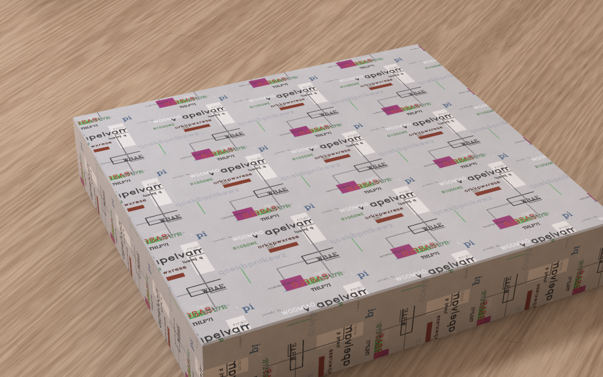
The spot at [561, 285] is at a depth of 22.1 inches.
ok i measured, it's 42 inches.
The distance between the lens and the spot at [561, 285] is 42 inches.
